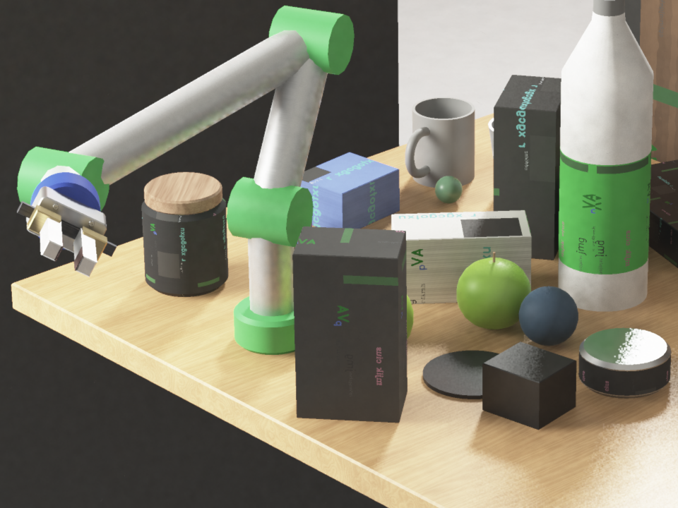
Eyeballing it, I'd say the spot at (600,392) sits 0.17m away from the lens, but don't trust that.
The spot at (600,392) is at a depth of 2.71m.
